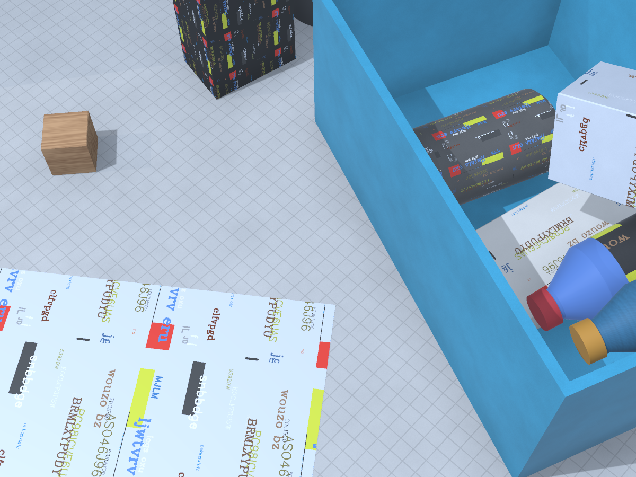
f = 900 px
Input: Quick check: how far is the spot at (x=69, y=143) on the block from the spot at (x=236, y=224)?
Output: 164mm
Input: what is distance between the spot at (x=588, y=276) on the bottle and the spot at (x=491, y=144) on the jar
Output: 150mm
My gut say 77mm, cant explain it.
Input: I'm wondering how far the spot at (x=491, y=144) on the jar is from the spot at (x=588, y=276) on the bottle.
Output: 150mm
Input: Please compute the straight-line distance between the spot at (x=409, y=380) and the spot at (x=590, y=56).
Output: 358mm
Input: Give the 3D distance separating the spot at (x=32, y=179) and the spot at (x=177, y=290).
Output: 185mm
